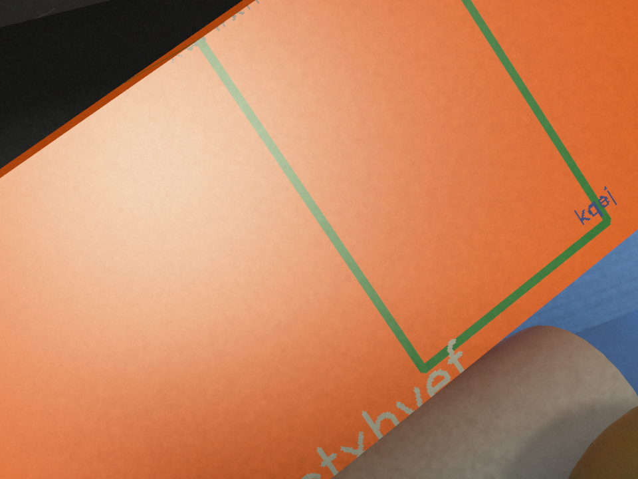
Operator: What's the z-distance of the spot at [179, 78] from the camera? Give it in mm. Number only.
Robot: 276
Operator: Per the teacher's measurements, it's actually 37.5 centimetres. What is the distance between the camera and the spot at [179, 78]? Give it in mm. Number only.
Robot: 375
